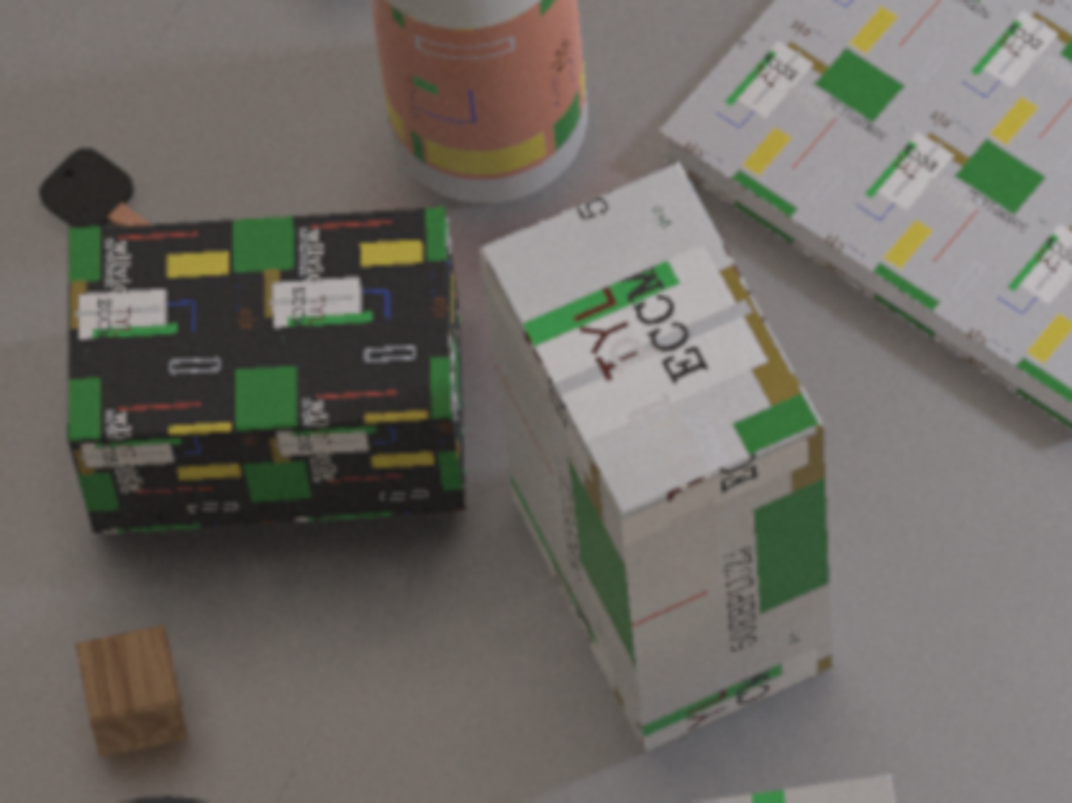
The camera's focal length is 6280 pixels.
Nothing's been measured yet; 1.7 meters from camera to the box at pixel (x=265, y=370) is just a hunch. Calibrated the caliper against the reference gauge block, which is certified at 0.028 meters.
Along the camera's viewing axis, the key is 1.97 meters out.
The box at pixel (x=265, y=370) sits 1.87 meters from the camera.
